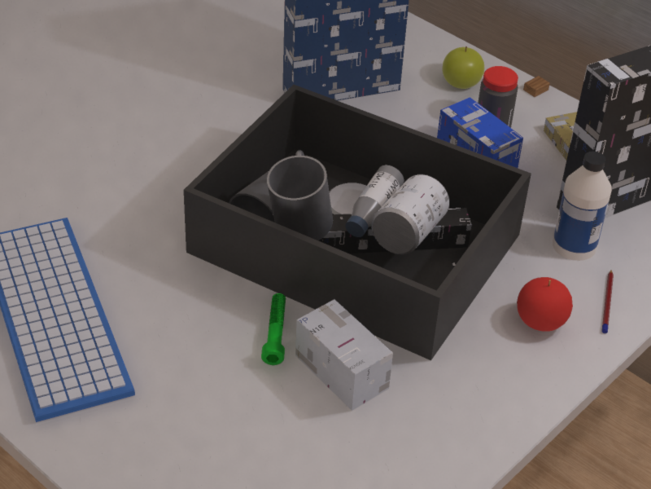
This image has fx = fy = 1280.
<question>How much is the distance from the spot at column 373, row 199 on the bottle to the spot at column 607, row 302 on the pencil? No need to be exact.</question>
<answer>0.4 m</answer>
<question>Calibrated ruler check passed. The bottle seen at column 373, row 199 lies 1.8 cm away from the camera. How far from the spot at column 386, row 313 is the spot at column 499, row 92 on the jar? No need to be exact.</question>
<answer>0.5 m</answer>
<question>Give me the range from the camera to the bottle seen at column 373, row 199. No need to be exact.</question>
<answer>It looks closer to 1.8 m, so I'd double-check that 1.8 cm.</answer>
